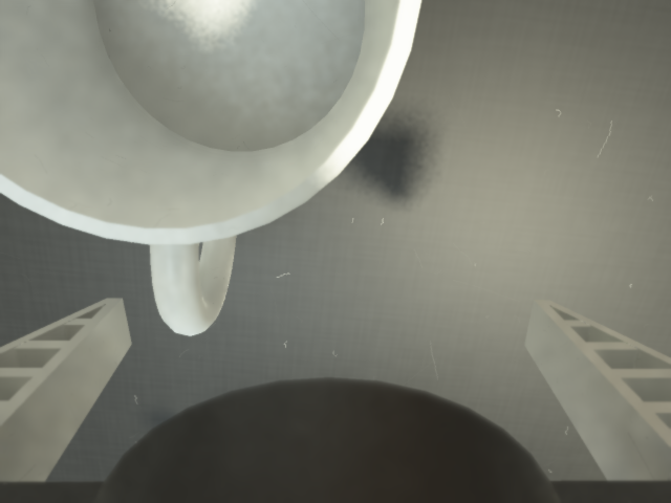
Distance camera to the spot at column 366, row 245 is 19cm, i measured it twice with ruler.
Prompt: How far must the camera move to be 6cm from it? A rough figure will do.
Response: 13cm.

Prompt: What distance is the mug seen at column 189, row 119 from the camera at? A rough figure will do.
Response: 16cm.

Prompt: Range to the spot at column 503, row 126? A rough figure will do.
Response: 17cm.

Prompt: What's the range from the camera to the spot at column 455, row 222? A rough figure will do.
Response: 19cm.

